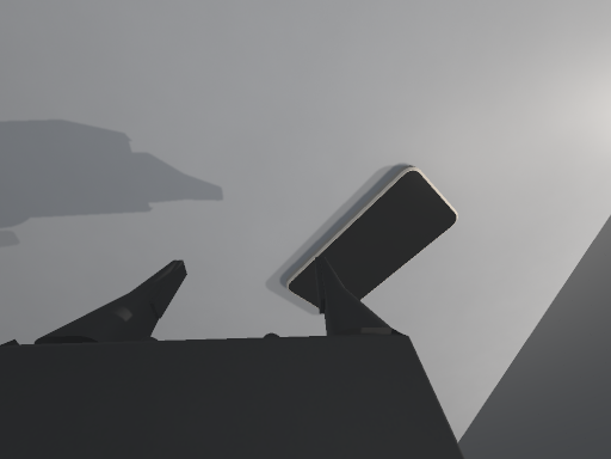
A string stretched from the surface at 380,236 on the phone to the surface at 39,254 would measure 10.3 inches.
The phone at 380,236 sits 8 inches from the camera.
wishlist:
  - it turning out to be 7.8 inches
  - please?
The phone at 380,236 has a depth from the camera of 8 inches.
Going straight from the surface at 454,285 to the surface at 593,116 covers 6.4 inches.
